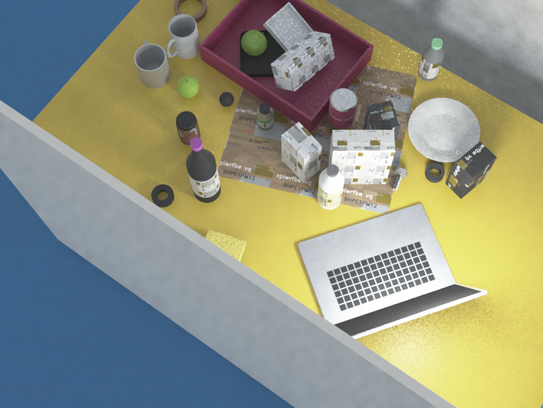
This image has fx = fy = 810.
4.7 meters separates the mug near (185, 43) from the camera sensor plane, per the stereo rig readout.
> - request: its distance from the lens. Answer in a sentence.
The answer is 4.7 meters.
